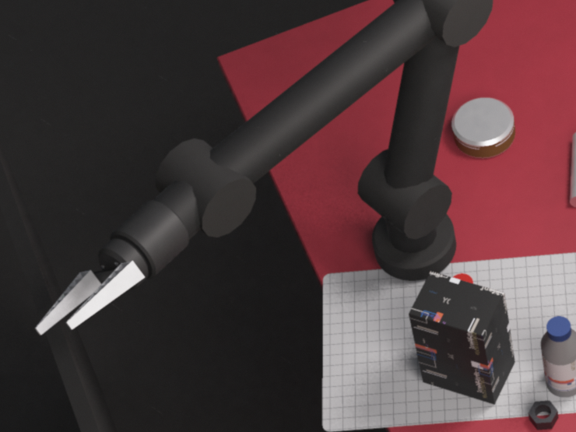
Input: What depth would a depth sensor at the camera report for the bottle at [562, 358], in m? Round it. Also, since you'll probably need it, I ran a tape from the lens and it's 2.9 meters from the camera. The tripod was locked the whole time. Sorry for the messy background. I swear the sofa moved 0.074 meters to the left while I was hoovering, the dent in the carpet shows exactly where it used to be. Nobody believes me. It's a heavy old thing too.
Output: According to the information above, 2.9 meters.
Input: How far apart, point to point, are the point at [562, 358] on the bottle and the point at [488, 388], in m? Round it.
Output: I get 0.1 meters.
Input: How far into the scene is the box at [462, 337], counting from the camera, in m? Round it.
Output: That's 2.9 meters.
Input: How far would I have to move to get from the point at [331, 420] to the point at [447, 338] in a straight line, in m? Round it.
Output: I get 0.2 meters.
